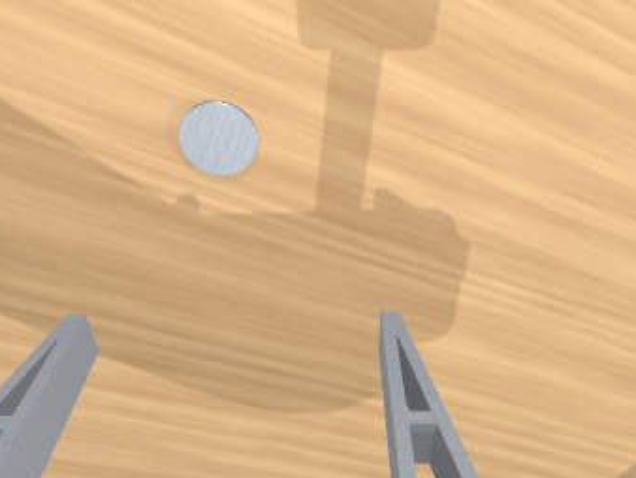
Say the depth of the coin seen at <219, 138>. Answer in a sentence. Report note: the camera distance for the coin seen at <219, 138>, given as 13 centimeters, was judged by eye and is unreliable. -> Relative to the camera, the coin seen at <219, 138> sits at a depth of 18.3 centimeters.
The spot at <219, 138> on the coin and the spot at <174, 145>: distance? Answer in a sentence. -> The 3D distance between the spot at <219, 138> on the coin and the spot at <174, 145> comes to 1.6 centimeters.
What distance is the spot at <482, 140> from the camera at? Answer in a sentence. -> Along the camera's viewing axis, the spot at <482, 140> is 18.9 centimeters out.
